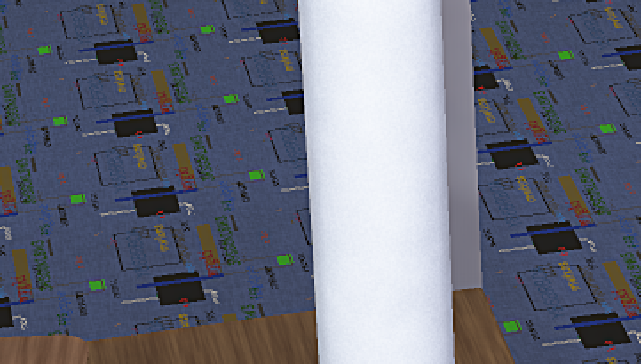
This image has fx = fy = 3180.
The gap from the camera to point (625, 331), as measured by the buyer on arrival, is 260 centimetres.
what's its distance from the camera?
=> 260 centimetres.
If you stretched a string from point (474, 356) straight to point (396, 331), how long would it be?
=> 57.5 centimetres.
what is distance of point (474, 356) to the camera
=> 134.2 centimetres.
